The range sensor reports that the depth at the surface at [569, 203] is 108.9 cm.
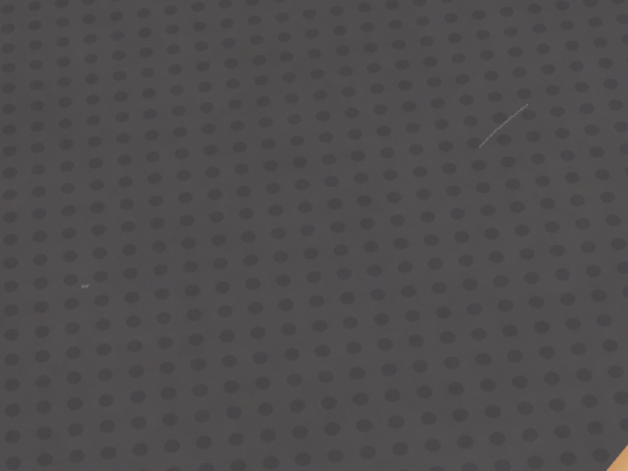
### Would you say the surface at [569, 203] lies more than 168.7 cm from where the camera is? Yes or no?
no

